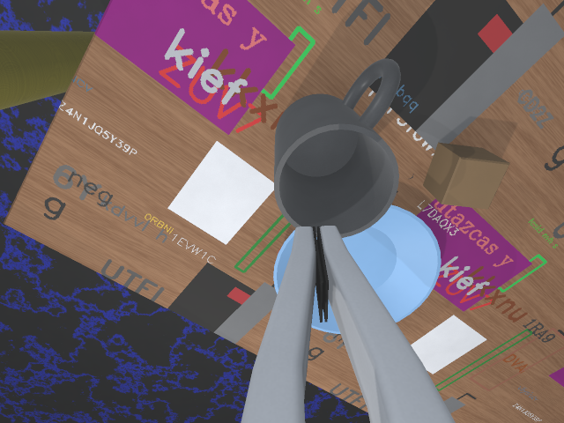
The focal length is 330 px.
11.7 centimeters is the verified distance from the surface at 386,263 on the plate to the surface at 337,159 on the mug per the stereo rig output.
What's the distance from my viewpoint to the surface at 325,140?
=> That's 25.4 centimeters.
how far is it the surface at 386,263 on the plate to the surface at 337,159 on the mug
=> You said it's 11.7 centimeters.
